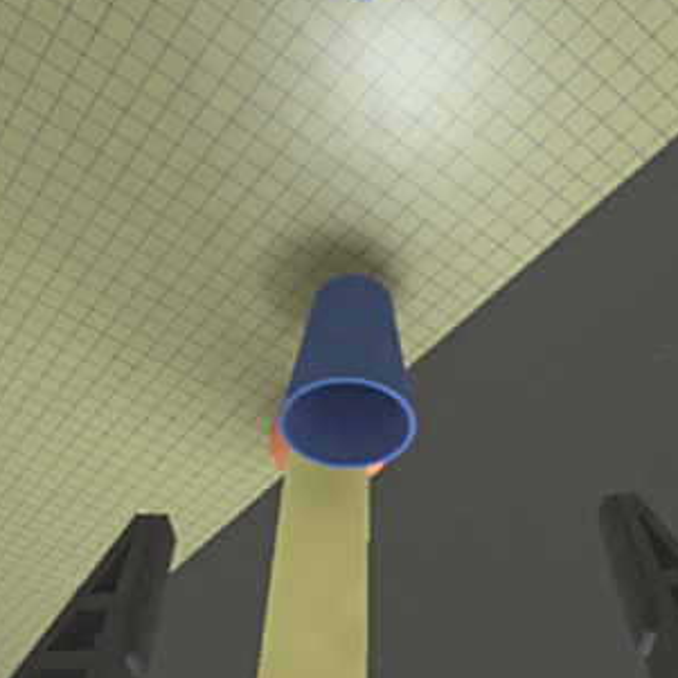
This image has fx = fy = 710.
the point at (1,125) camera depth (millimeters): 391
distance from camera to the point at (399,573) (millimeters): 2097
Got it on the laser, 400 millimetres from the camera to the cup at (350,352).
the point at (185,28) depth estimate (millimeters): 360
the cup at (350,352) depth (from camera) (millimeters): 400
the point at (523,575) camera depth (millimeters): 2158
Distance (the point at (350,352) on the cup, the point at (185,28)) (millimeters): 195
